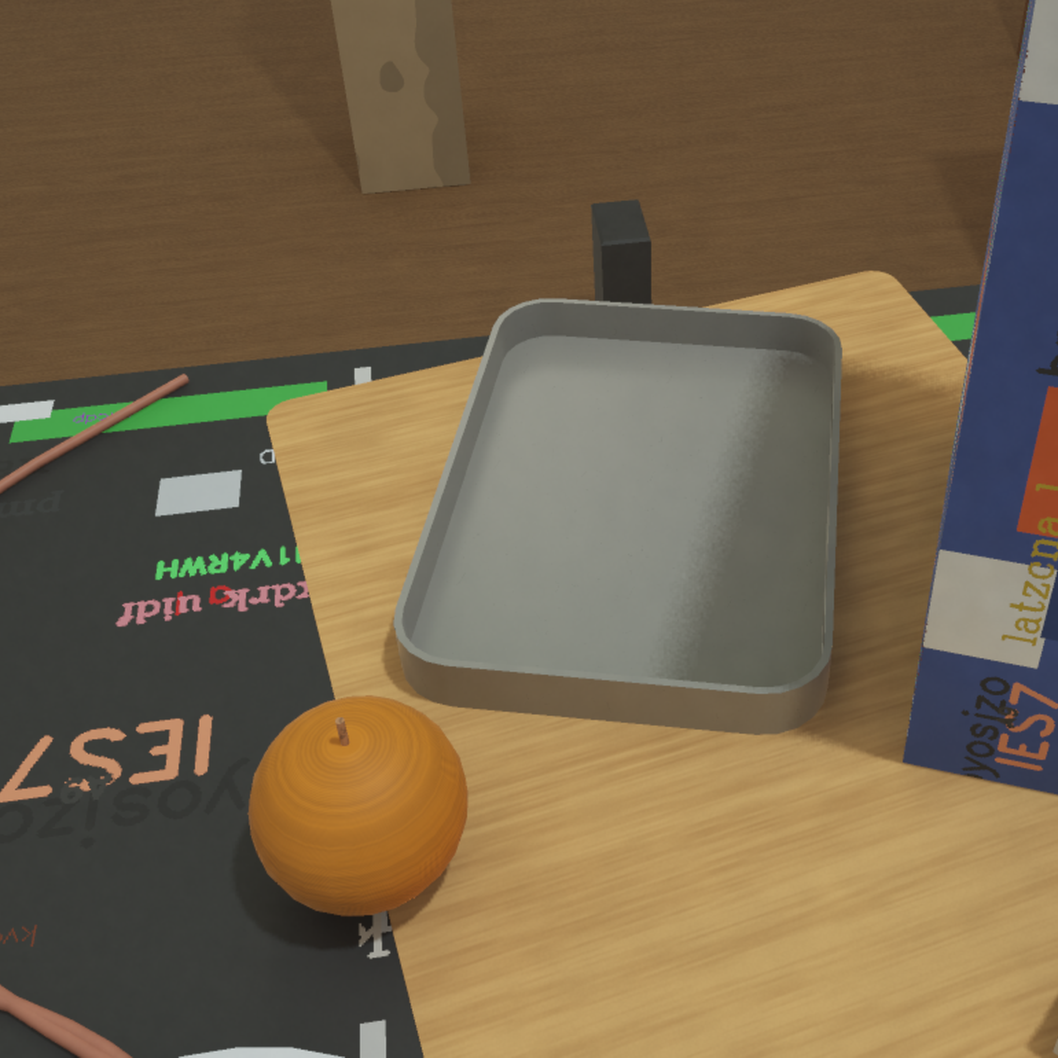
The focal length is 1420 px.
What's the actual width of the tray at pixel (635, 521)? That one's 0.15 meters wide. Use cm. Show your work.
Real span = 15.0 cm (your figure)
There's nothing to calculate: the width is 15.0 cm.
